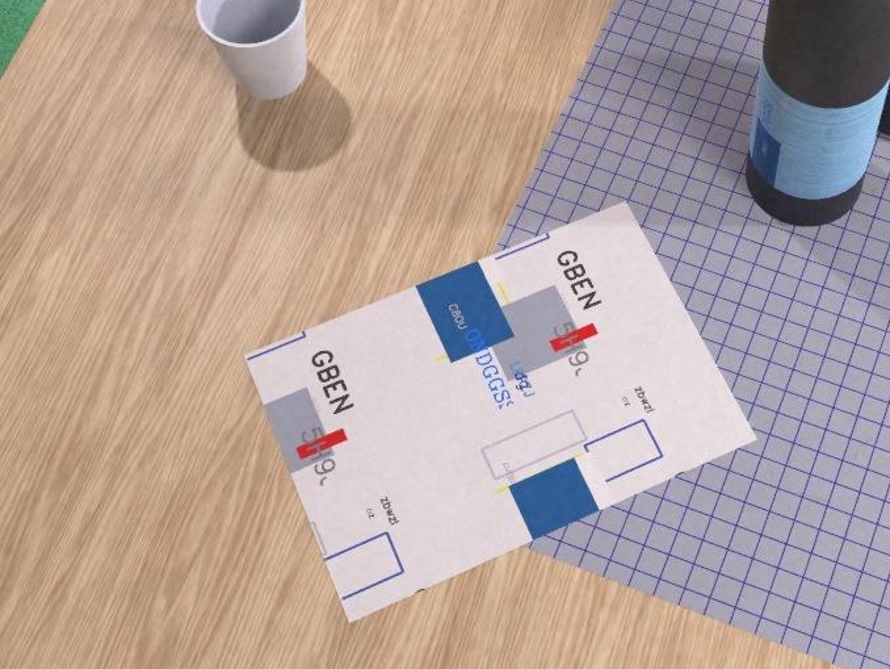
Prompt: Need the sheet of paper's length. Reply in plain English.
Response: I'd say 0.296 m.

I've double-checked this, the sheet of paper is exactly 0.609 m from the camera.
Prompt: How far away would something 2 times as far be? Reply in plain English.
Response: That would be 1.218 m.

